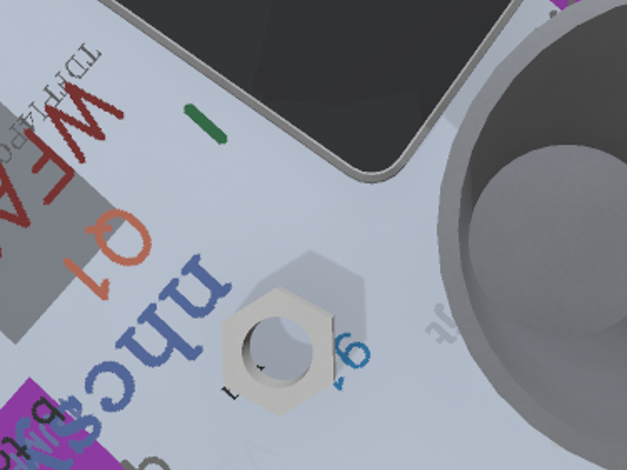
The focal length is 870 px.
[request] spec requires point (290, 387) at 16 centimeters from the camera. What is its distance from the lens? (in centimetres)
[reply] ~19.8 cm
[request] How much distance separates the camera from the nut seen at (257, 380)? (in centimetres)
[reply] ~20 cm
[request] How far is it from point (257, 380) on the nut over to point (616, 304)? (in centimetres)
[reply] ~8.5 cm
